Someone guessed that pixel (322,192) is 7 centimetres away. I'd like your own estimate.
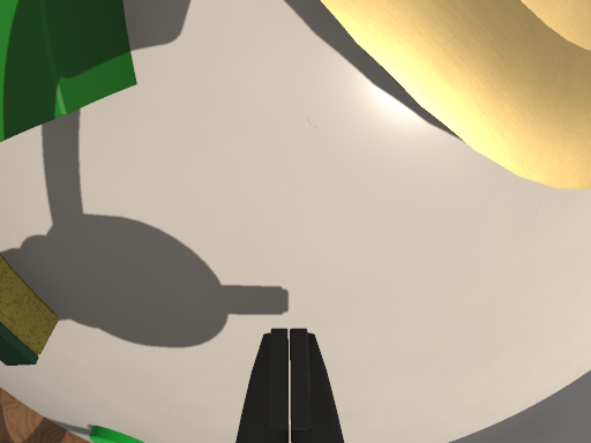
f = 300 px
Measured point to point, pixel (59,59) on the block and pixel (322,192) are 8 centimetres apart.
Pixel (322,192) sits 9 centimetres from the camera.
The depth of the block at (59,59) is 4 centimetres.
